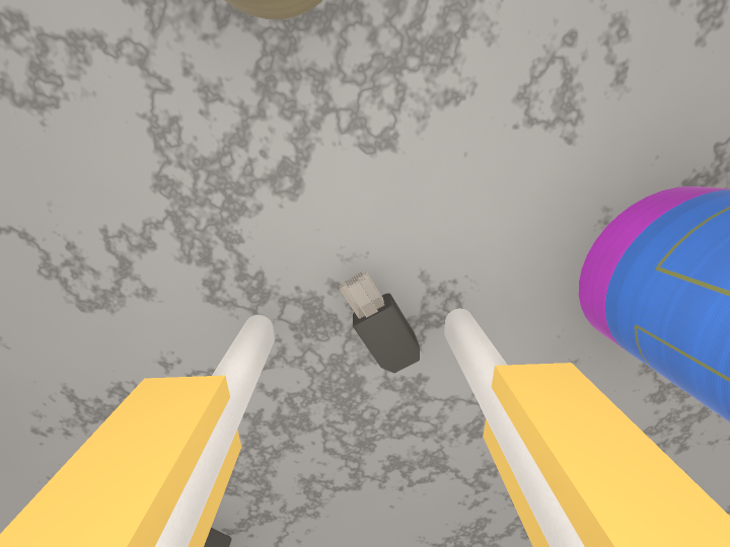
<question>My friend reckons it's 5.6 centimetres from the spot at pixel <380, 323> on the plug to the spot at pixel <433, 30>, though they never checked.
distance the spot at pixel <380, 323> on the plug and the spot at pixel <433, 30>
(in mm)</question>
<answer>100 millimeters</answer>
